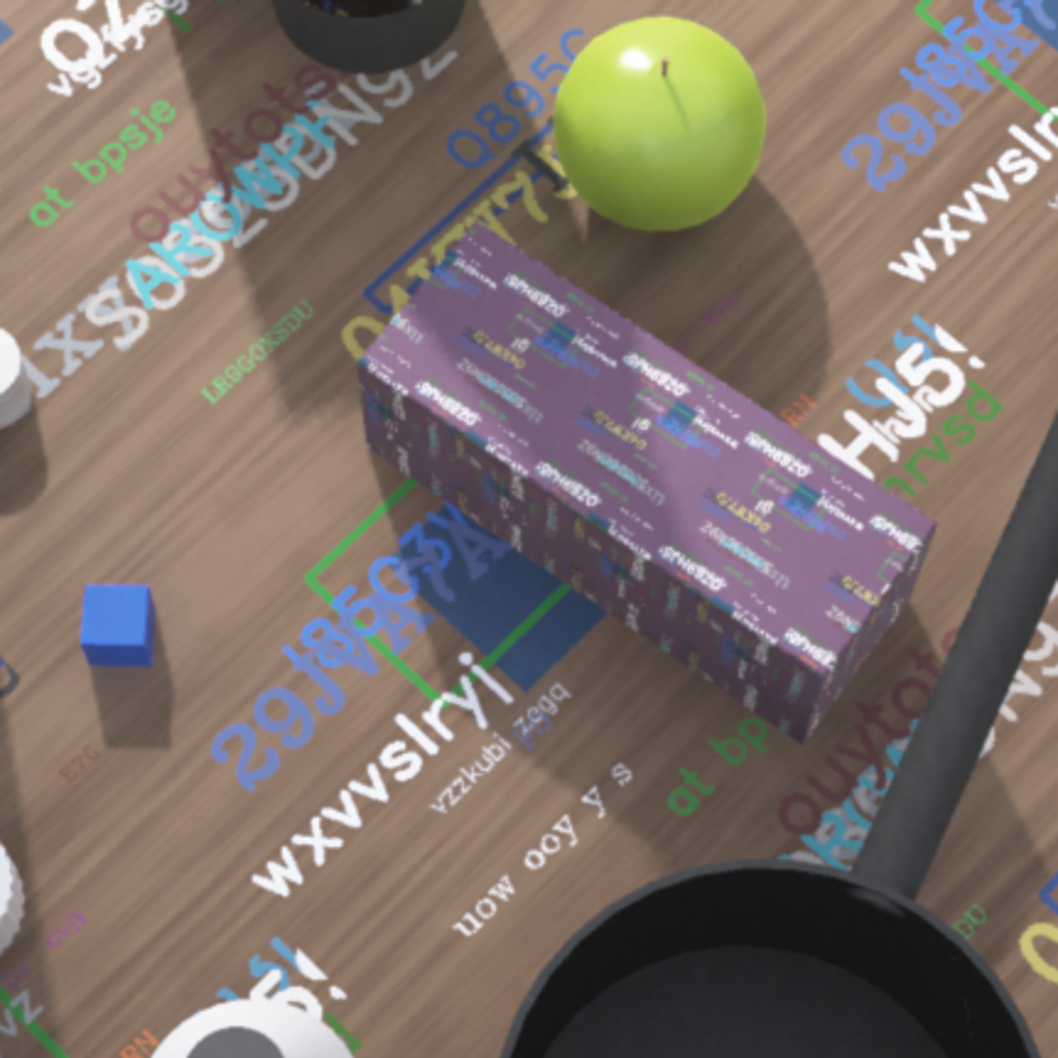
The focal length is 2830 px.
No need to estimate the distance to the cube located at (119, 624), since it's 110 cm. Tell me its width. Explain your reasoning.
Depth = 110.0 cm, as given
Edge pixels: (82, 624), (153, 627)
Size in pixels = sqrt((153 - 82)^2 + (627 - 624)^2) = 71 px
Real size = depth * size in pixels / focal length = 110.0 * 71 / 2830 = 2.8 cm
